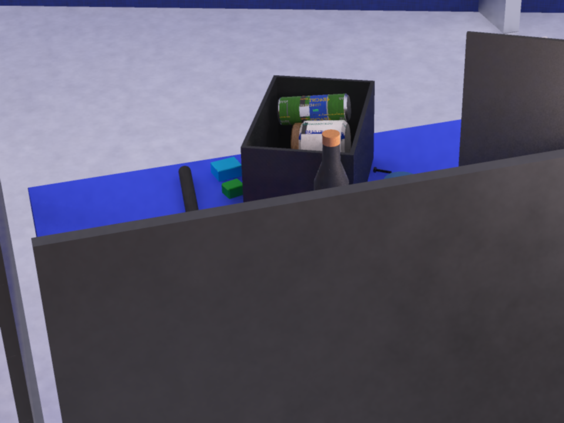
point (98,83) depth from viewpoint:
14.6 feet.
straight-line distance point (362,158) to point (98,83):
8.2 feet.
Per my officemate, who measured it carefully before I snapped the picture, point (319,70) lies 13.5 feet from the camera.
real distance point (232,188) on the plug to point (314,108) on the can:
0.7 feet.
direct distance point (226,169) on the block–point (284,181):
0.7 feet.
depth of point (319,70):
13.5 feet.
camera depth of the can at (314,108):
6.5 feet.
